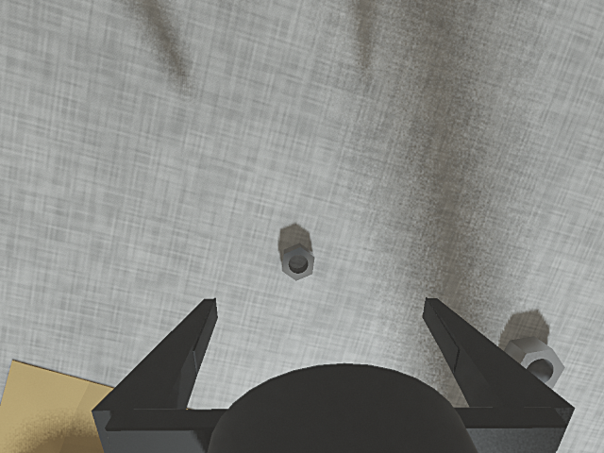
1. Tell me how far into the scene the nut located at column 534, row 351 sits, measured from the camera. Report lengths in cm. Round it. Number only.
23
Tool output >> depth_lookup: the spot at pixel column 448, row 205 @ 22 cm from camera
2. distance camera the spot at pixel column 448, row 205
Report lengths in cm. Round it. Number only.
22
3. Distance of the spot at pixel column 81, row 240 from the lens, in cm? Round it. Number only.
21
